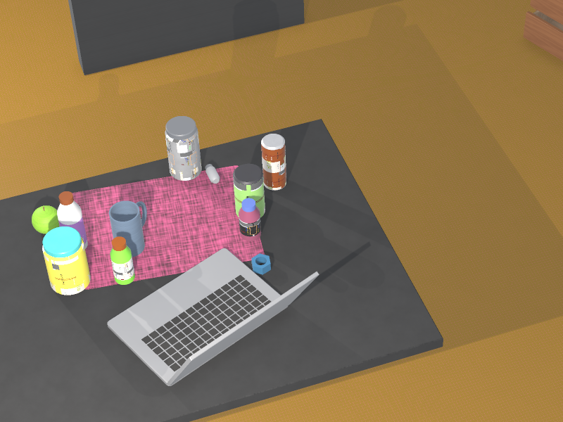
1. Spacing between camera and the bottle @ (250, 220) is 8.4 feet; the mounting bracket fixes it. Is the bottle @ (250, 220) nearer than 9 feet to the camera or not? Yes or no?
Yes.
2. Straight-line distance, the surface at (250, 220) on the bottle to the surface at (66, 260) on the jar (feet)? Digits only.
1.2
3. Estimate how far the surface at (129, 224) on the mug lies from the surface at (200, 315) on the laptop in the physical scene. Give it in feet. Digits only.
0.7
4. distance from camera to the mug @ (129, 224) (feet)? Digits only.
8.3
